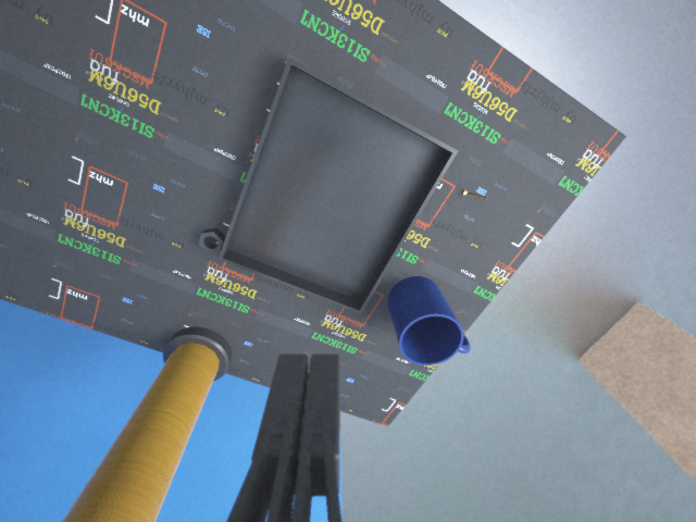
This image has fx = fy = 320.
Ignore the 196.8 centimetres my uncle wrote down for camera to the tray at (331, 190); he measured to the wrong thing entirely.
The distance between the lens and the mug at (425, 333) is 43.5 centimetres.
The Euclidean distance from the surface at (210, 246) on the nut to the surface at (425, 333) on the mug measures 29.8 centimetres.
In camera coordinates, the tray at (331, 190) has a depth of 37.6 centimetres.
